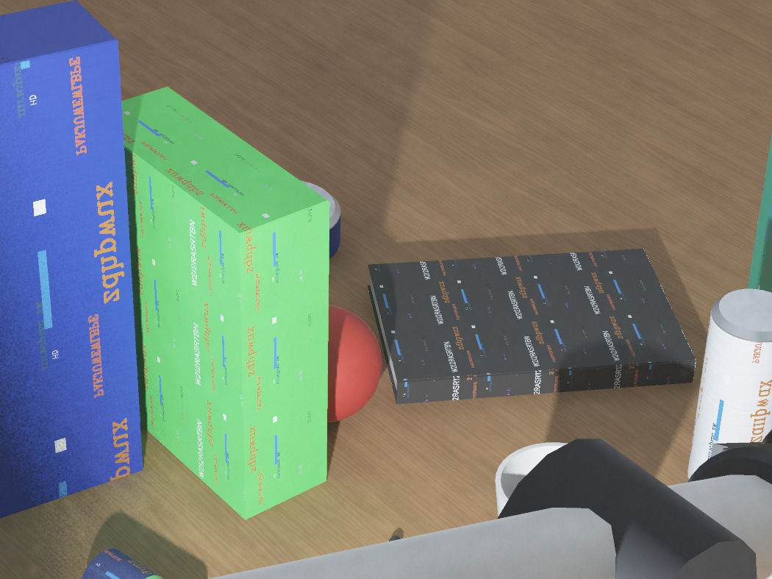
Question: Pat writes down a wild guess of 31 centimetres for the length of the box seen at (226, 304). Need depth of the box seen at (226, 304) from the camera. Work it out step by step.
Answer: True size ≈ 23.6 cm
Edges: (223, 126), (246, 518)
Size in the image = √((246 − 223)² + (518 − 126)²) = 393 px
Focal length ≈ 1910 px
Distance from the camera = focal length × true size / size in the image = 1910 × 23.6 / 393 = 114.7 cm
